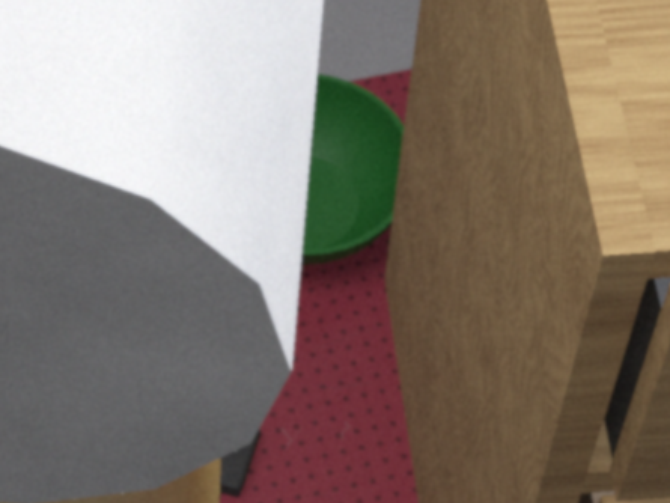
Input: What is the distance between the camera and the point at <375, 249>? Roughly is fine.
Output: 115 cm.
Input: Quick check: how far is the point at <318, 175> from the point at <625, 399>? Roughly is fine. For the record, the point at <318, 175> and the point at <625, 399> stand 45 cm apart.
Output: 45 cm.
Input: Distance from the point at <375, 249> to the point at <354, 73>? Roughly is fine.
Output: 90 cm.
